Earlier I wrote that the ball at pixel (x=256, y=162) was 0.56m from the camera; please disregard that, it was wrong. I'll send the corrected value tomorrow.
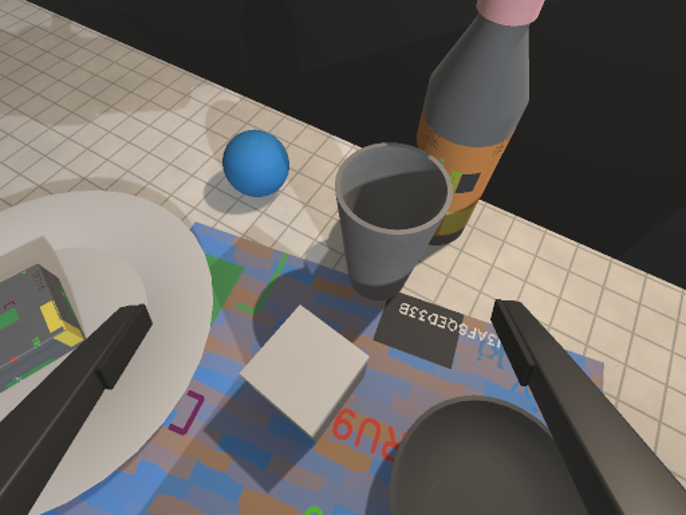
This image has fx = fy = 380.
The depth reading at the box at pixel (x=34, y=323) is 0.26m.
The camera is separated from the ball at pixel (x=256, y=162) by 0.31m.
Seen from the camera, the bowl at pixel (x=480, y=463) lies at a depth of 0.24m.
